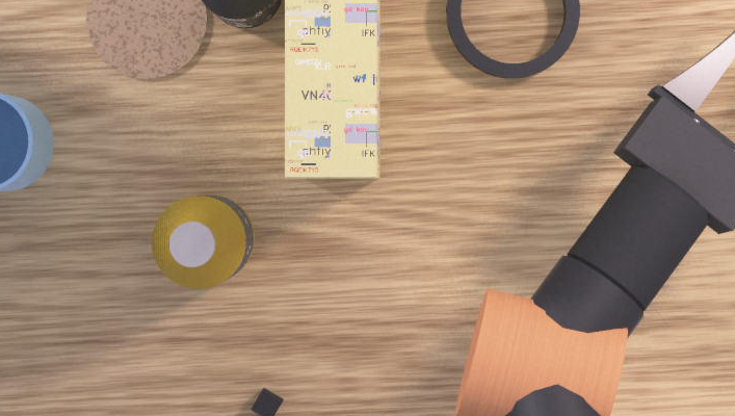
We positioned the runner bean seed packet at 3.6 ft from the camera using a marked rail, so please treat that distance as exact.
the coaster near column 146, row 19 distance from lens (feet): 5.9
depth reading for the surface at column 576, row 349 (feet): 5.2
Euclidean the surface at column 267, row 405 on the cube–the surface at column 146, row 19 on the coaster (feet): 1
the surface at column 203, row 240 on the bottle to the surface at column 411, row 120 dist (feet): 0.8
